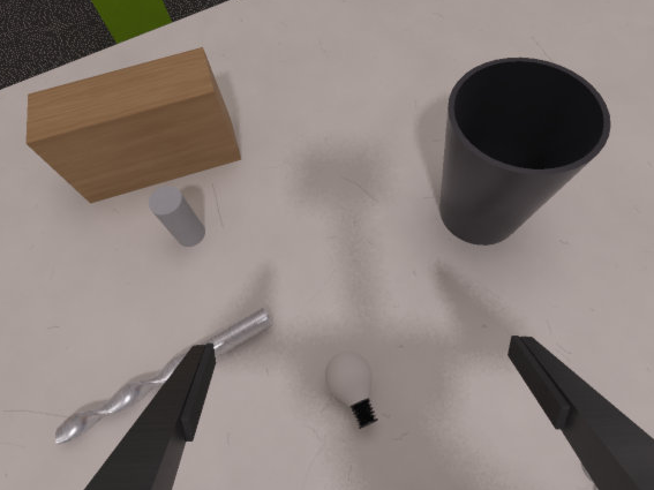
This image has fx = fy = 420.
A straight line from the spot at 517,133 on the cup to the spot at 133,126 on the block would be 24.3cm long.
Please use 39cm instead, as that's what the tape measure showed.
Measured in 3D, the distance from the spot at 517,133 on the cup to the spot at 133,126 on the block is 39cm.
